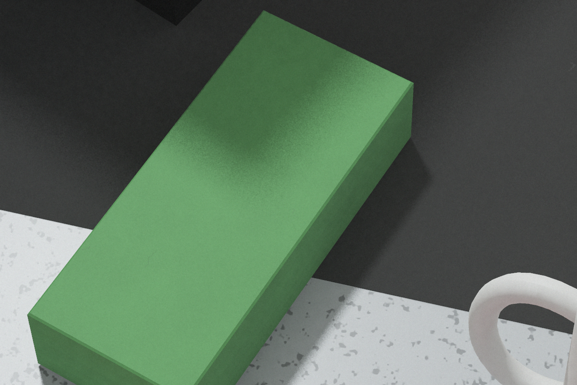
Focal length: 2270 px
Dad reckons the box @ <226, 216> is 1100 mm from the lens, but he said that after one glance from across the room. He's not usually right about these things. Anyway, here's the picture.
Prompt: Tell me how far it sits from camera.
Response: 815 mm

